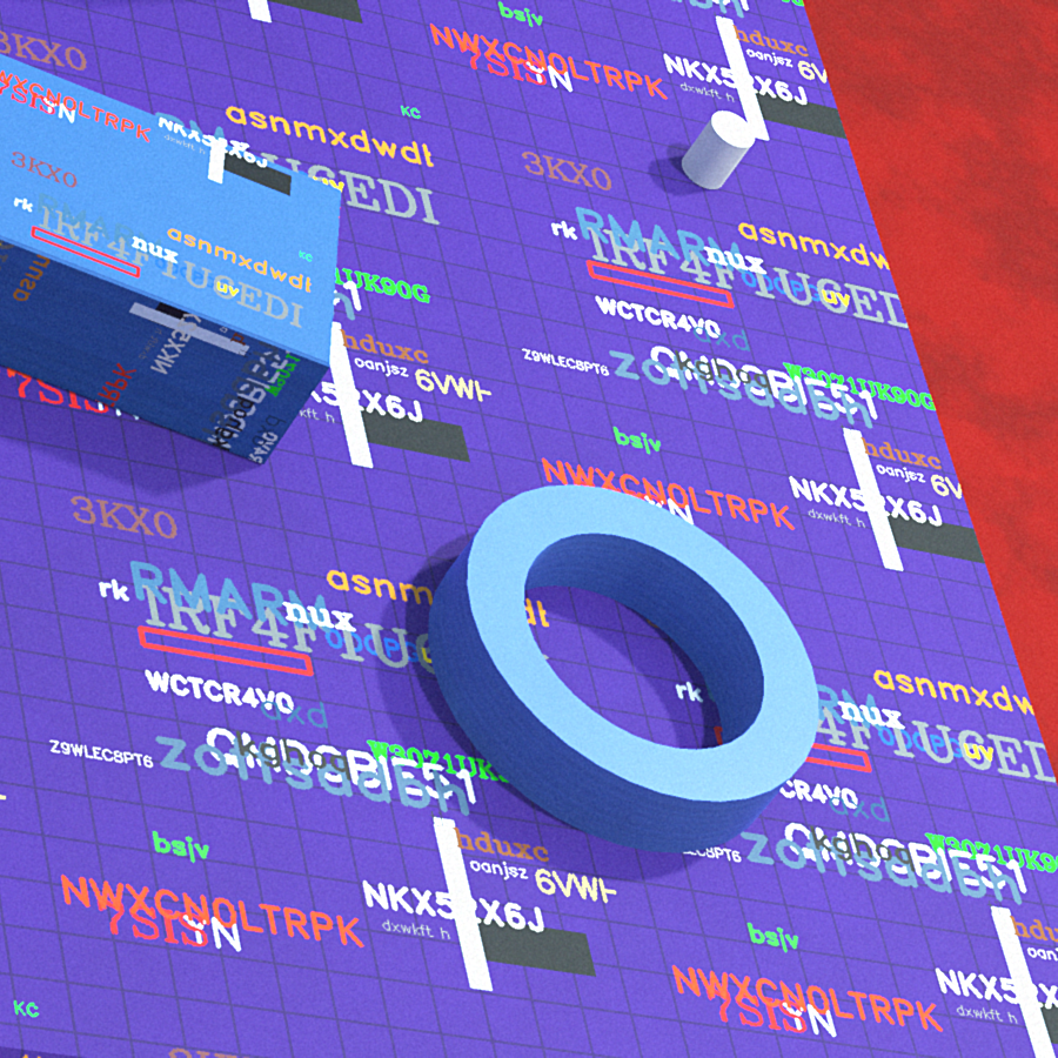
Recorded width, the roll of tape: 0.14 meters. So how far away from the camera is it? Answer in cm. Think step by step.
Actual size ≈ 14.0 cm (as stated)
Edges: (469, 540), (774, 797)
Apparent size = √((774 - 469)² + (797 - 540)²) = 399 px
Focal length ≈ 4960 px
Depth = focal length · actual size / apparent size = 4960 · 14.0 / 399 = 174.0 cm
